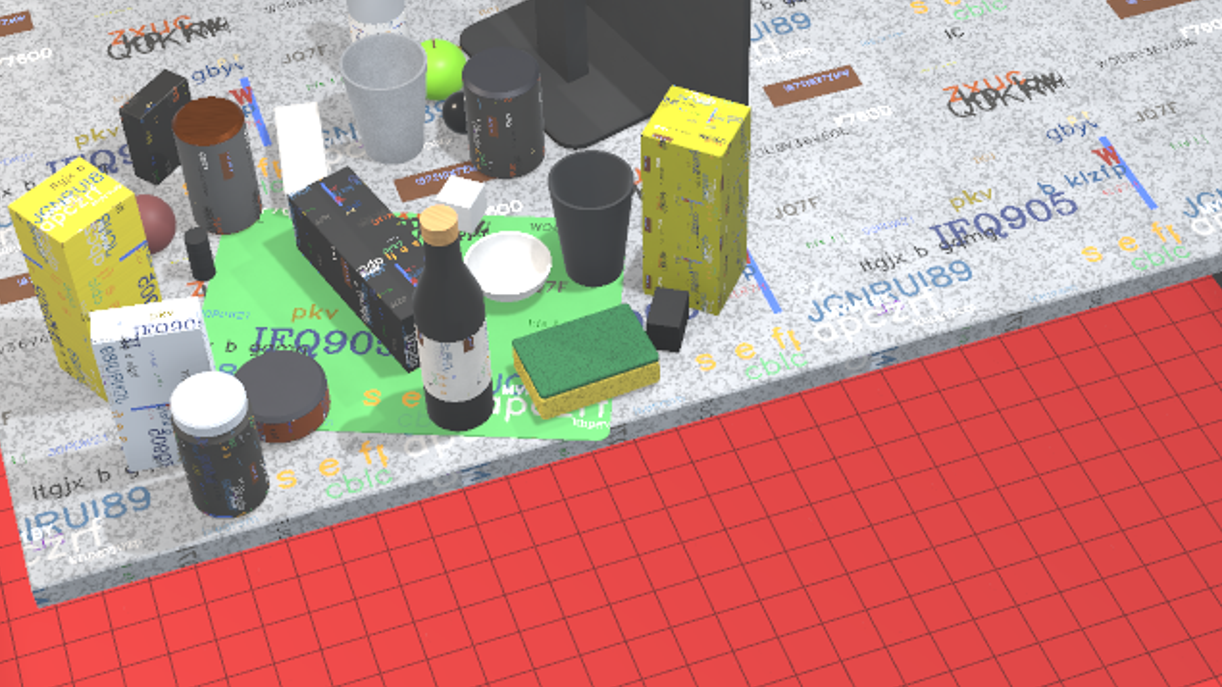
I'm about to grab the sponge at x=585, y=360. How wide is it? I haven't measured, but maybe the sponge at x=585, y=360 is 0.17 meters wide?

0.08 meters

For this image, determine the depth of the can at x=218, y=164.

1.98 meters

